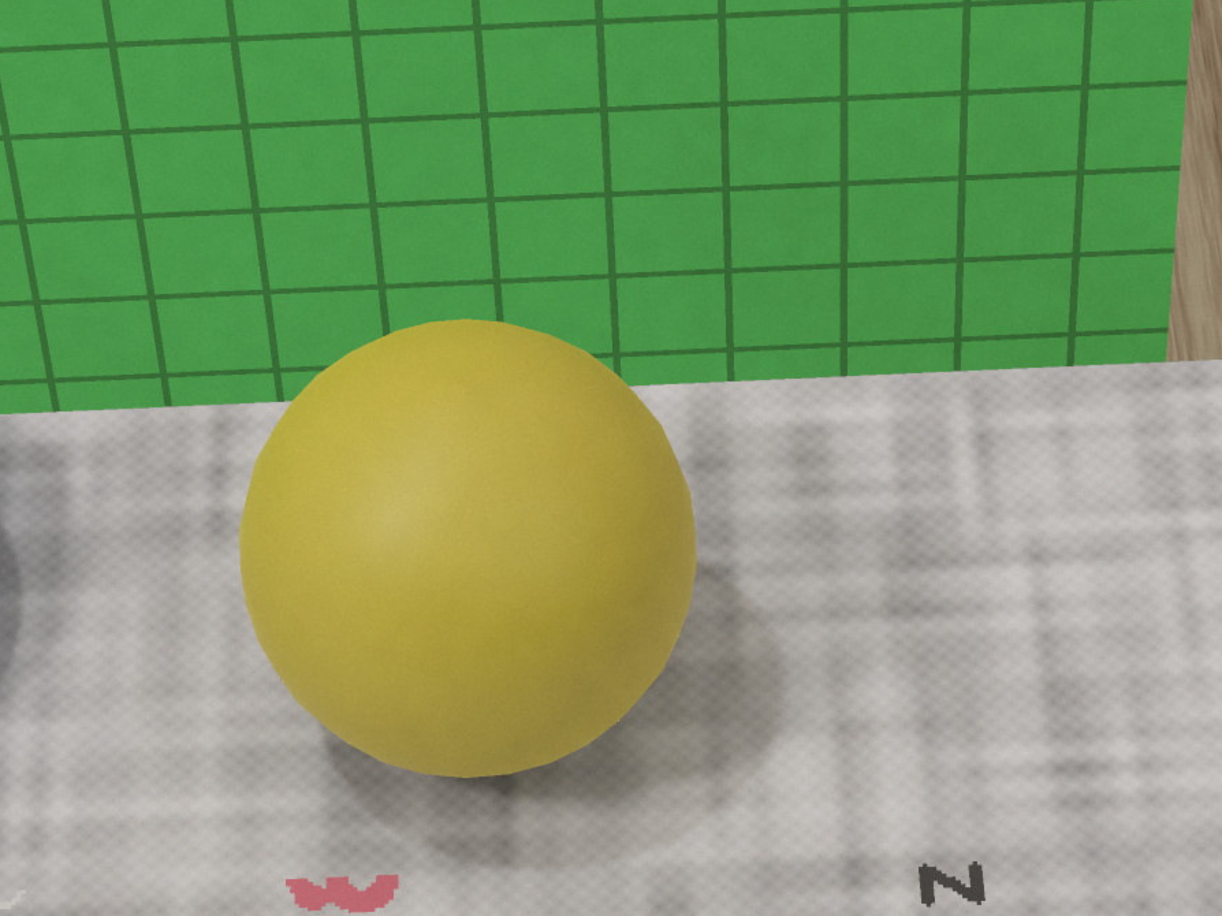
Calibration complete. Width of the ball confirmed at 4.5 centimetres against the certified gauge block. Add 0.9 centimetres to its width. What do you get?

5.4 centimetres

